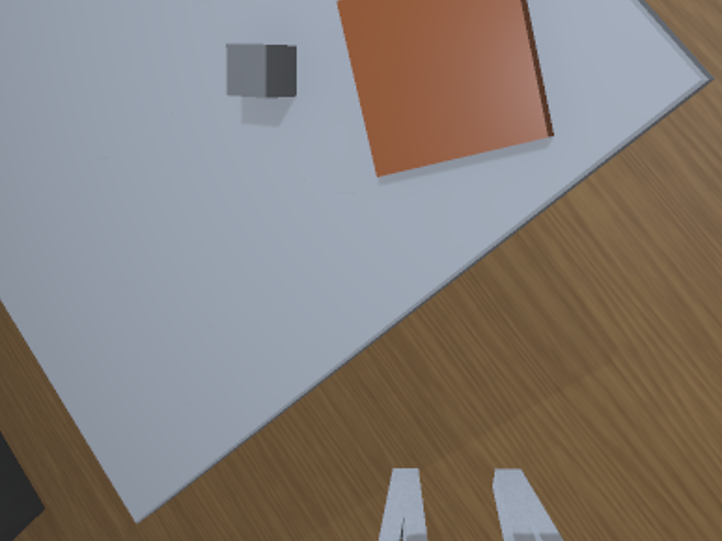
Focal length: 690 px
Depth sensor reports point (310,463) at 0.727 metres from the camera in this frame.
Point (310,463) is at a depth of 0.727 metres.
